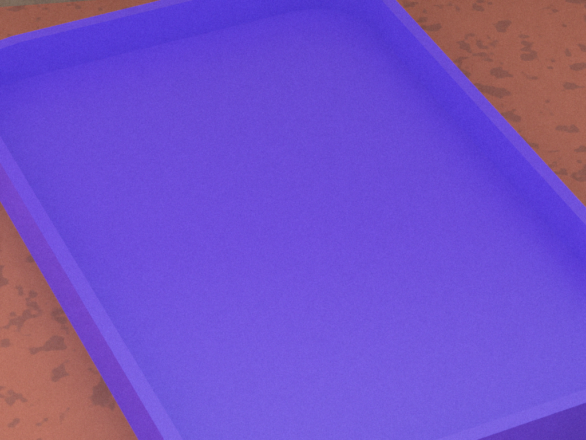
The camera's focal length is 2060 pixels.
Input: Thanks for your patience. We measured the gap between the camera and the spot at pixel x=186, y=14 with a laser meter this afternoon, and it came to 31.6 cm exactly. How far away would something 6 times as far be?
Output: 189.6 cm
